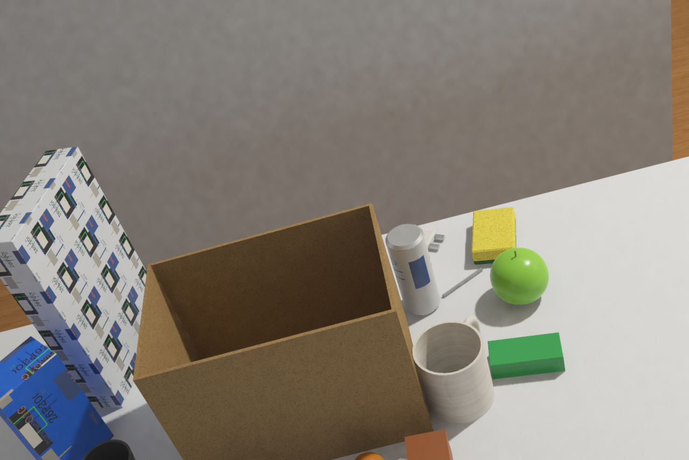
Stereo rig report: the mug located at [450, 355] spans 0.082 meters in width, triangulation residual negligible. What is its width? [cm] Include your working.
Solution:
Physical size = 8.2 cm (your figure)
There's nothing to calculate: the width is 8.2 cm.
